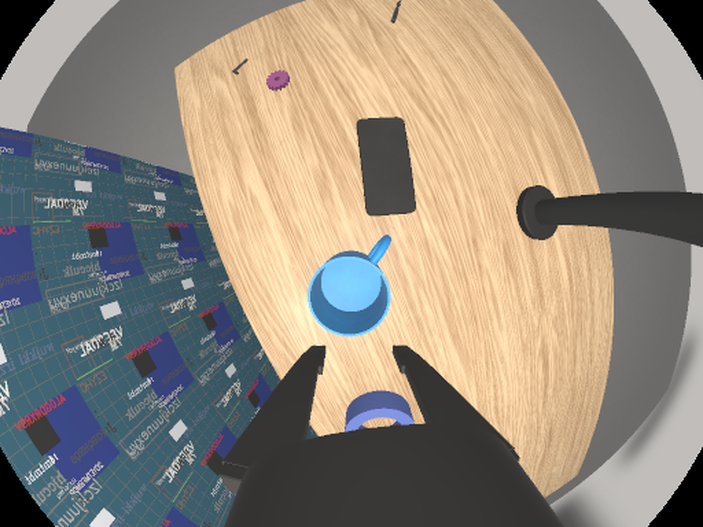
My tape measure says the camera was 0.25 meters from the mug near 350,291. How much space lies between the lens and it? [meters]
0.25
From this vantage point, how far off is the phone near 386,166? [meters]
0.231
